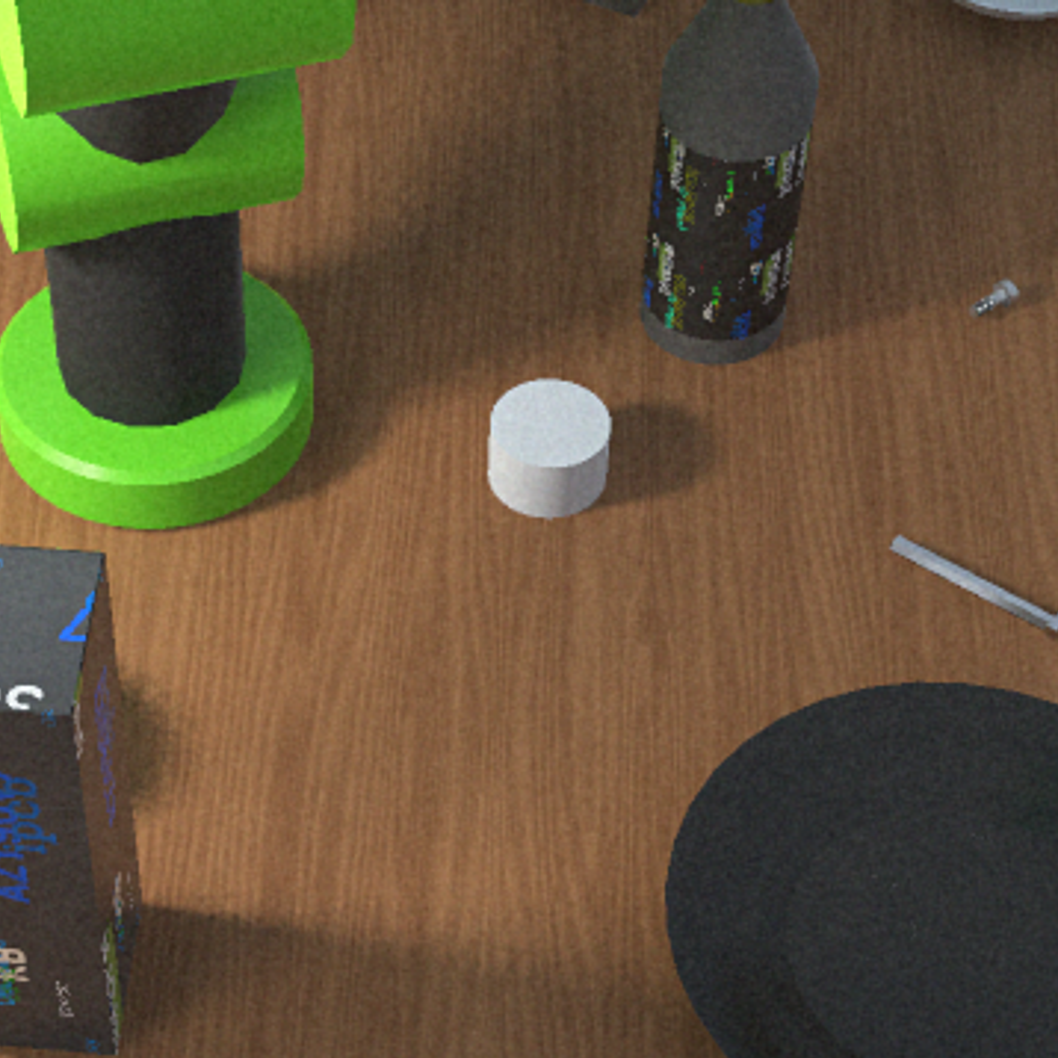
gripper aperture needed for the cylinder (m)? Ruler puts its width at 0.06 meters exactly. No need to estimate: it's 0.06 meters.
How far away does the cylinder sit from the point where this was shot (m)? It's 1.61 meters away.
